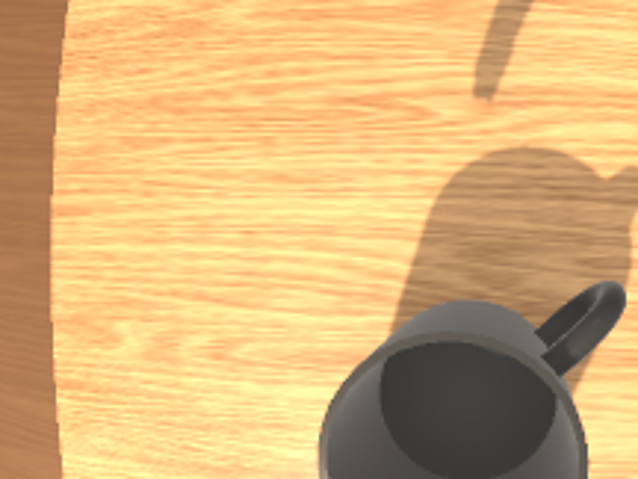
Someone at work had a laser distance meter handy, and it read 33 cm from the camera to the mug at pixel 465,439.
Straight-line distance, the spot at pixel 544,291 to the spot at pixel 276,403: 14.6 cm.
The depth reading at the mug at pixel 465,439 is 33 cm.
